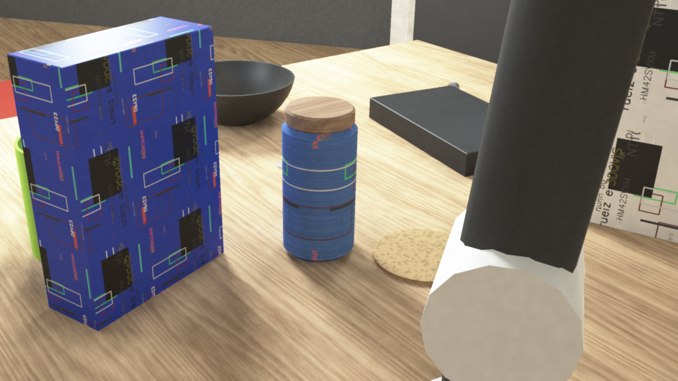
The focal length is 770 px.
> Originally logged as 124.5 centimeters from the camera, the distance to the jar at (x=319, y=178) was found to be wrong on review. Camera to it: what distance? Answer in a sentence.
The distance from the camera to the jar at (x=319, y=178) is 69.4 centimeters.
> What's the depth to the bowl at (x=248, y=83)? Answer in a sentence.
The distance from the camera to the bowl at (x=248, y=83) is 114.8 centimeters.
